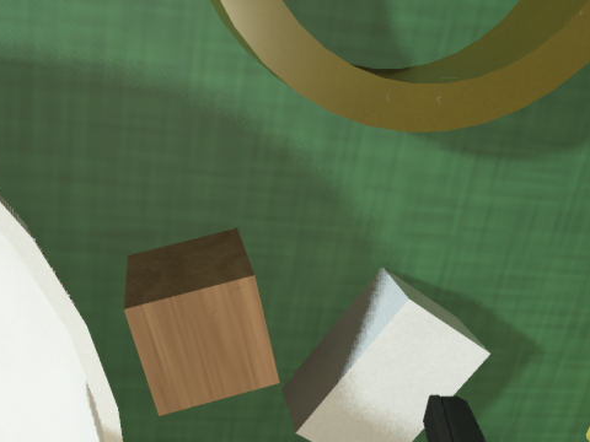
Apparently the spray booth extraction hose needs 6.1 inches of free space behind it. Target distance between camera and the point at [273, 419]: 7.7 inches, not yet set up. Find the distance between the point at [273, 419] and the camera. approximately 7 inches
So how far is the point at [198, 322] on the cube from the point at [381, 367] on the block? approximately 2 inches
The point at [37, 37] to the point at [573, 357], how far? approximately 6.7 inches
